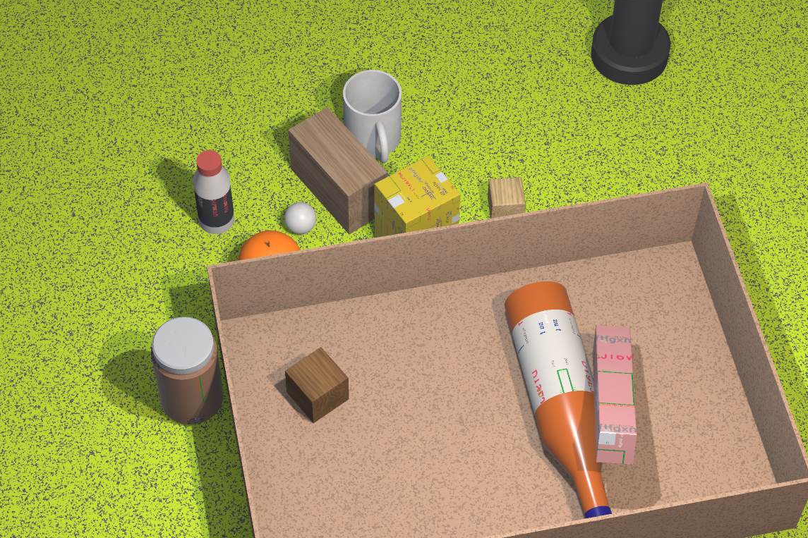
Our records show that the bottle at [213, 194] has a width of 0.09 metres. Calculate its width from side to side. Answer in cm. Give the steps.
Actual size = 9.0 cm (from the question)
There's nothing to calculate: the width is 9.0 cm.
